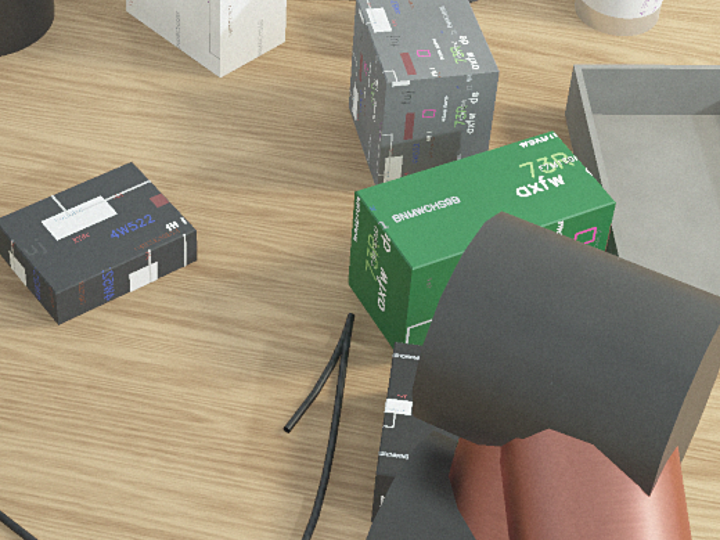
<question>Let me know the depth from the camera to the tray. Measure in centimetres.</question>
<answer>106.5 cm</answer>
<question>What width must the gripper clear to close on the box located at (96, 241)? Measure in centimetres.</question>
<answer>9.4 cm</answer>
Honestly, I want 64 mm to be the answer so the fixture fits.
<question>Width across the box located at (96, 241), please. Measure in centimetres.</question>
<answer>9.4 cm</answer>
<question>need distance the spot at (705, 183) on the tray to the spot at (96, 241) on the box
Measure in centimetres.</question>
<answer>37.2 cm</answer>
